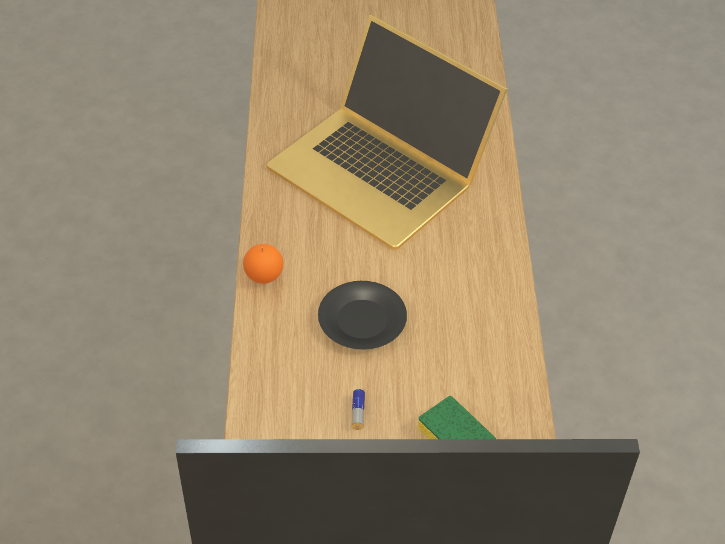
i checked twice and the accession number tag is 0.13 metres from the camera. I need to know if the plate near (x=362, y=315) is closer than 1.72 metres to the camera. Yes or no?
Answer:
no
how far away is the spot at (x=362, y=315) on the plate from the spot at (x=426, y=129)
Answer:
0.46 metres
